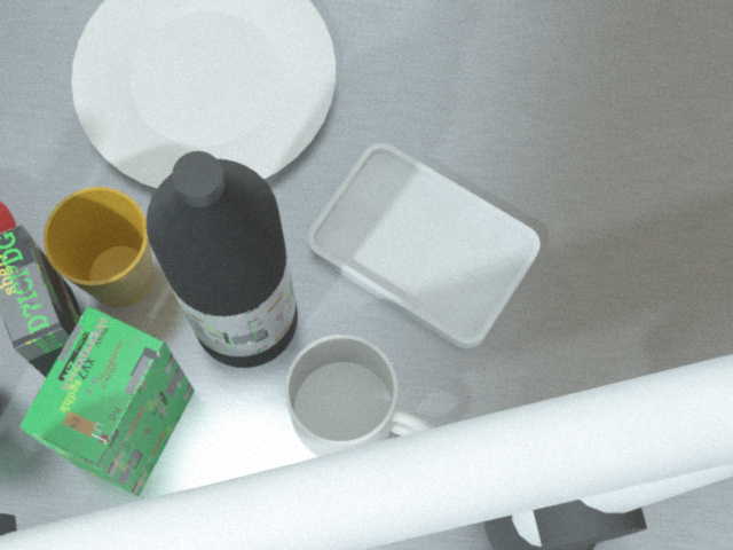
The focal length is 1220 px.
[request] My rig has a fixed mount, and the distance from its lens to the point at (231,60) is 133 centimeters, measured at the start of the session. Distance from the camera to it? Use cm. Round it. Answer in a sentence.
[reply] Measured from the camera, the point at (231,60) is 133 centimeters away.
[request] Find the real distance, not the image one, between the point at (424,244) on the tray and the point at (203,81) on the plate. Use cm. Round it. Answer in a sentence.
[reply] The point at (424,244) on the tray and the point at (203,81) on the plate are 30 centimeters apart.
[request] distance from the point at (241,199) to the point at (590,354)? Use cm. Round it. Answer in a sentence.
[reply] Taking depth into account, the point at (241,199) and the point at (590,354) are 46 centimeters apart.
